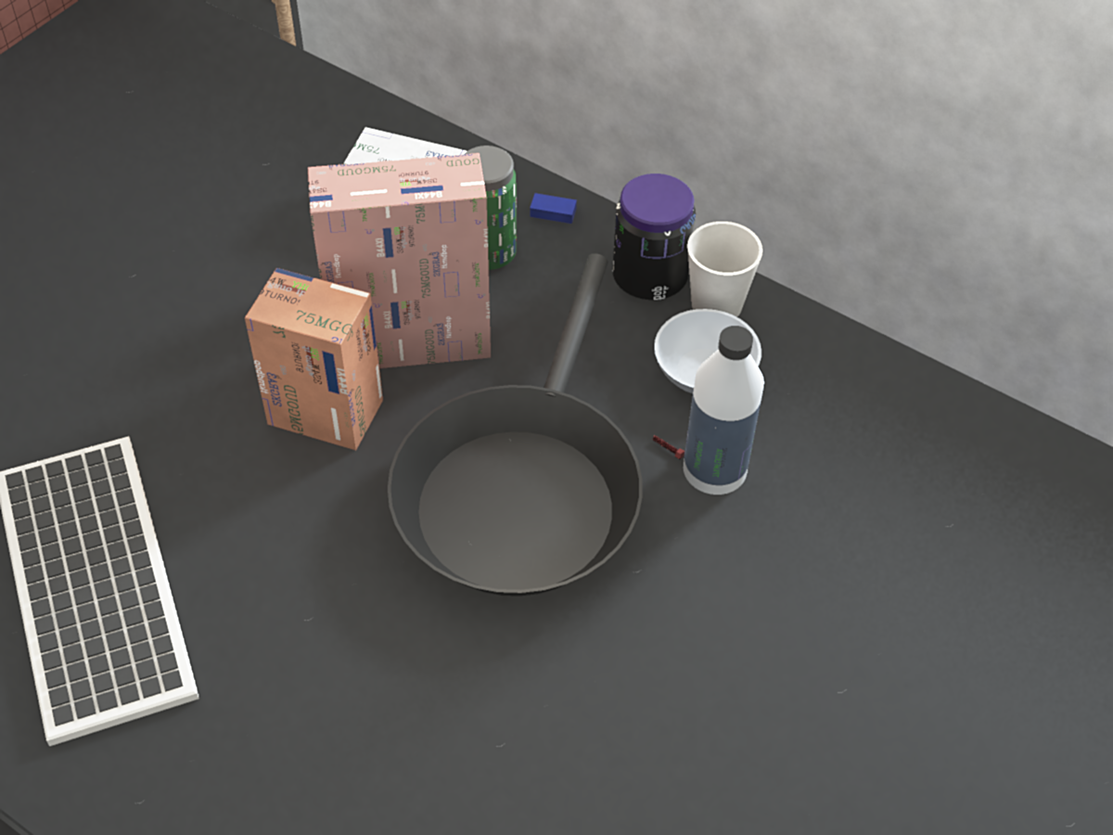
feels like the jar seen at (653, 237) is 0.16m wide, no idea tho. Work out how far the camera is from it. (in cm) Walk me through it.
Actual span ~ 7.6 cm
Opposite edges: (615, 234), (688, 238)
Span in pixels = sqrt((688 - 615)**2 + (238 - 234)**2) = 73 px
Focal length ~ 1540 px
Depth = focal length * actual span / span in pixels = 1540 * 7.6 / 73 = 160.3 cm
